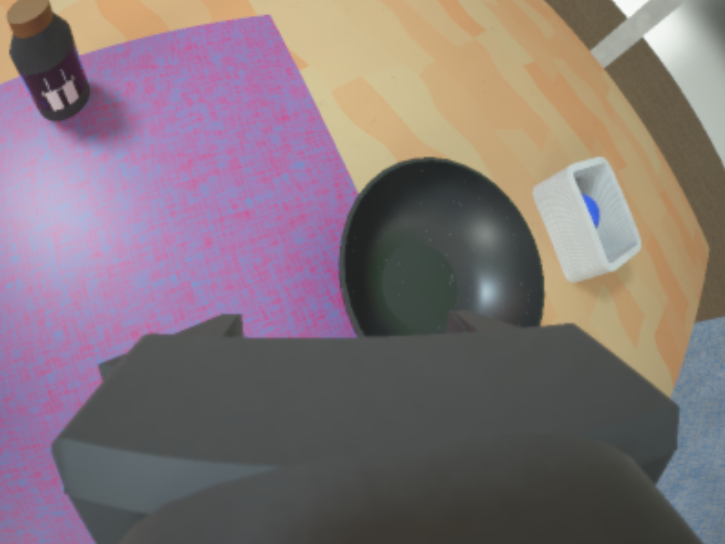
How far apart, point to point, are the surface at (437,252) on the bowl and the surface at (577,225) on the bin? approx. 14.9 cm
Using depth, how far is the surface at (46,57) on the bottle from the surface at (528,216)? approx. 41.8 cm
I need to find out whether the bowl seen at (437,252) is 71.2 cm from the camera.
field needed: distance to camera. approx. 30.8 cm
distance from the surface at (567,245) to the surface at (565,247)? approx. 0.3 cm
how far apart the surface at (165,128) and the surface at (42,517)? approx. 29.7 cm
